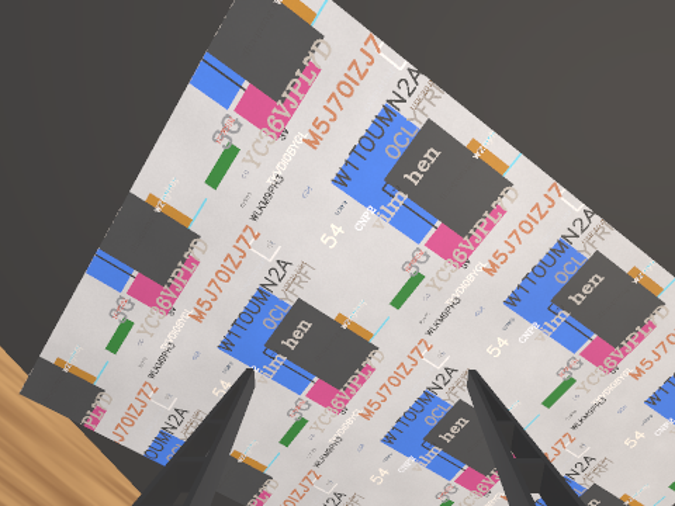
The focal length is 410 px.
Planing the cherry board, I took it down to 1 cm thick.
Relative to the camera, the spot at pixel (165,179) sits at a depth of 16 cm.
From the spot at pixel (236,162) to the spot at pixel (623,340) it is 18 cm.
